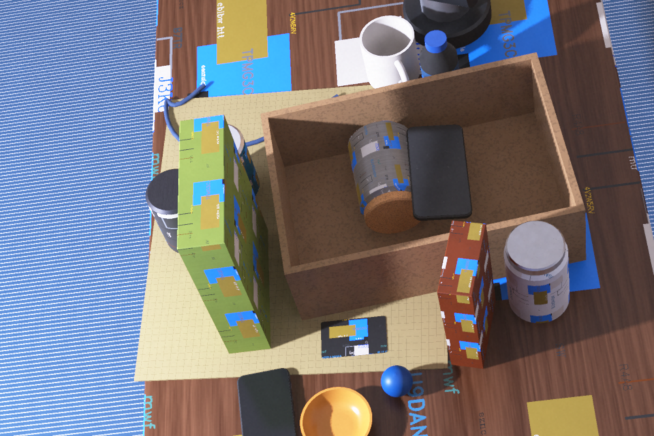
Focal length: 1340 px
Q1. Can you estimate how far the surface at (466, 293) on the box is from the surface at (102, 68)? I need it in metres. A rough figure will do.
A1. I'd say 1.7 meters.

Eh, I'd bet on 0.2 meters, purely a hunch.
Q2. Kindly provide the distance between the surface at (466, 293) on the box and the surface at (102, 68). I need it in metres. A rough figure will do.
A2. About 1.7 meters, straight-line.

